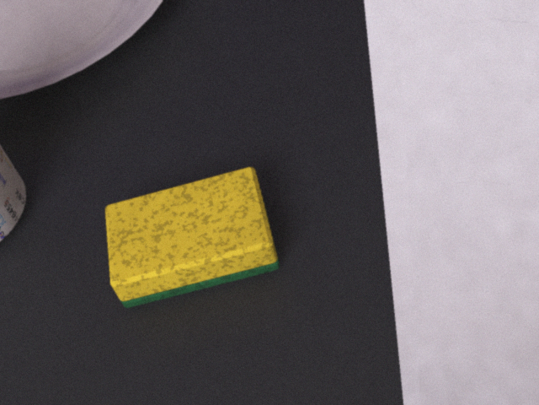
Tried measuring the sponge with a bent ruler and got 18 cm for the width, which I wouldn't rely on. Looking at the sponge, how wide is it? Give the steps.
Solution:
Distance: about 42.8 cm
Edges: (173, 187), (198, 288)
Apparent size = sqrt((198 - 173)^2 + (288 - 187)^2) = 104 px
Focal length: about 780 px
Physical size = distance * apparent size / focal length = 42.8 * 104 / 780 = 5.7 cm
